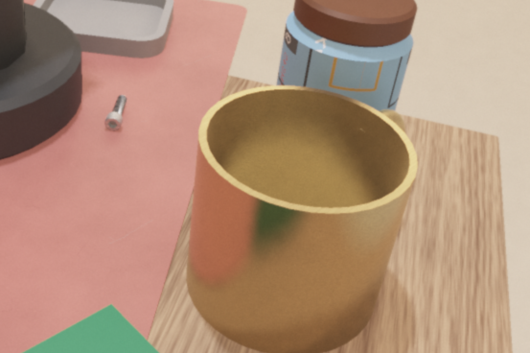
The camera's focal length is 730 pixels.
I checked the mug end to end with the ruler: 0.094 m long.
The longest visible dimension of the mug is 0.094 m.
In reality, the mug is 0.067 m wide.
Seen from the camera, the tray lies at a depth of 0.425 m.
